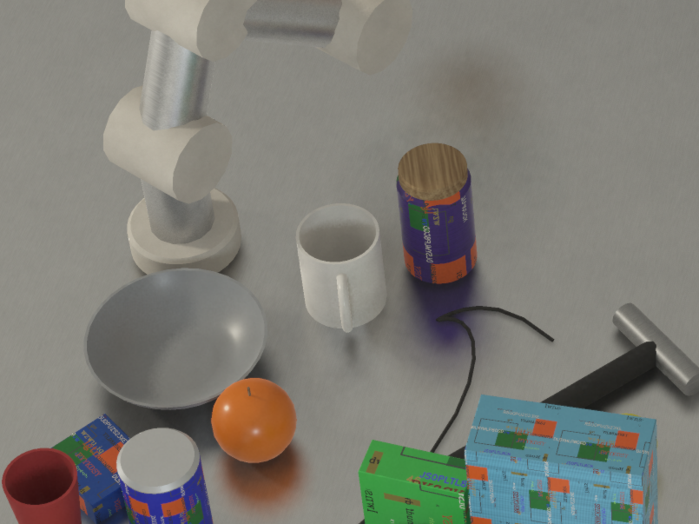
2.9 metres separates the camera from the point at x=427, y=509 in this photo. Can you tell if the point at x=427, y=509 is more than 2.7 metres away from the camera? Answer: yes
